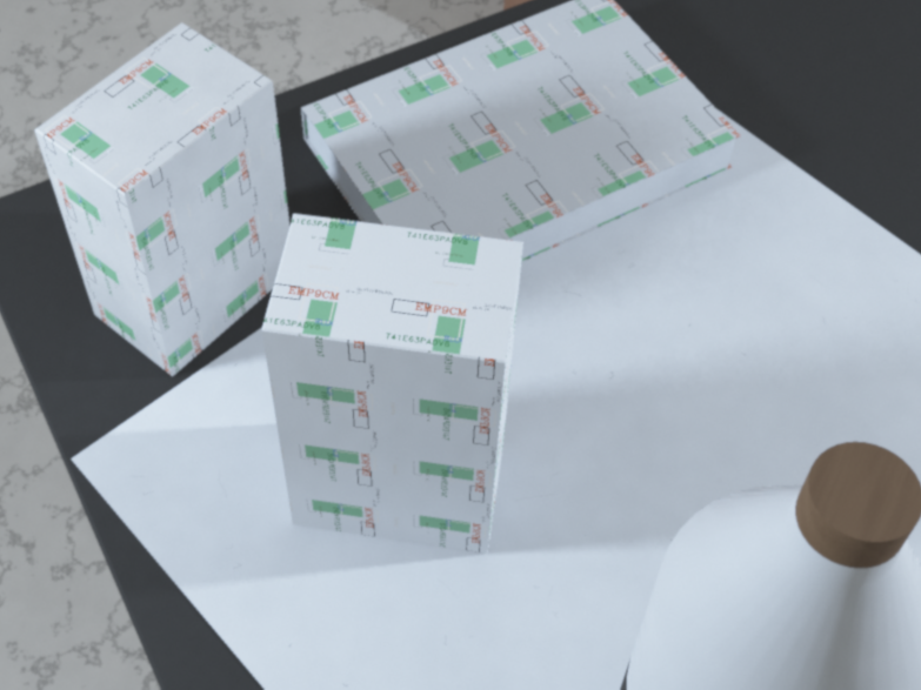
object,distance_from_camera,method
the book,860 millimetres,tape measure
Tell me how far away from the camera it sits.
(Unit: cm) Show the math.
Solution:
Distance ≈ 86.0 cm (as stated)
So the depth is 86.0 cm.
